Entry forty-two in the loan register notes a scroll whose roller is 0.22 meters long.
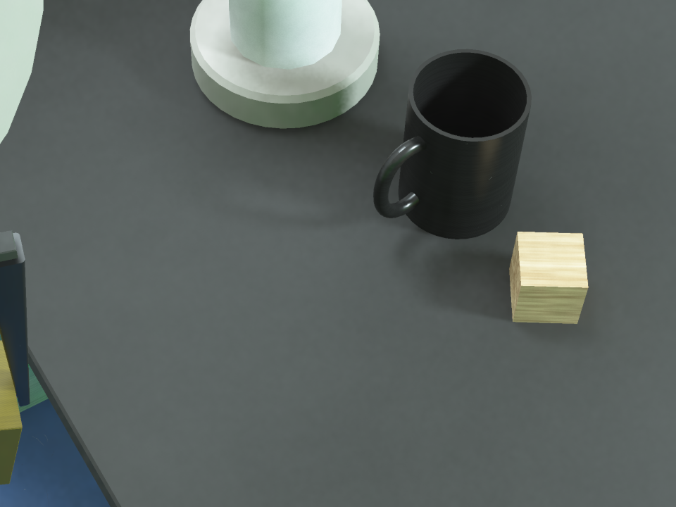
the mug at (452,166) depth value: 0.937 meters
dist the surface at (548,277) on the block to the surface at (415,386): 0.11 meters
